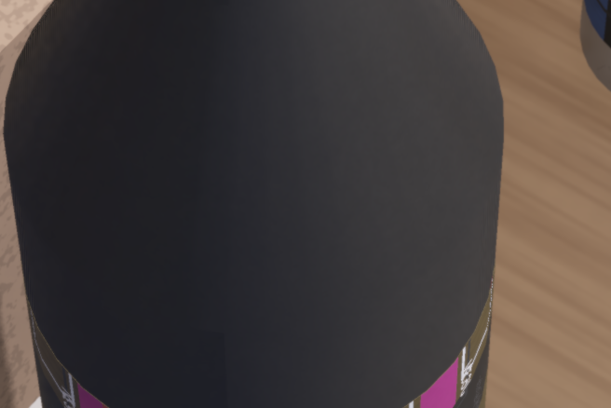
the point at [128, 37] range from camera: 49.6 cm.
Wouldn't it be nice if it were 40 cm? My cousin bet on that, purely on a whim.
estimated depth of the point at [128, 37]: 49.6 cm.
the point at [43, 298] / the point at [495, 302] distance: 20.7 cm.
